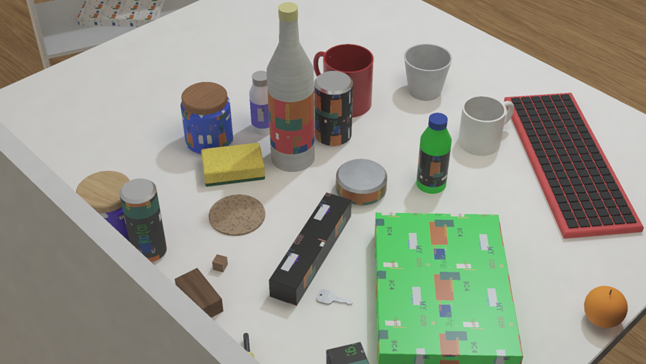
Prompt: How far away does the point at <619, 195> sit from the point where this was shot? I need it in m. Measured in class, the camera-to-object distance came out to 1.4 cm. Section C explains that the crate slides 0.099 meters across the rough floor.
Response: That 1.4 cm doesn't fit this picture. I'd estimate 1.43 meters.

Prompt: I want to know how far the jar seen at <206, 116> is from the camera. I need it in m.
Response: 1.47 meters

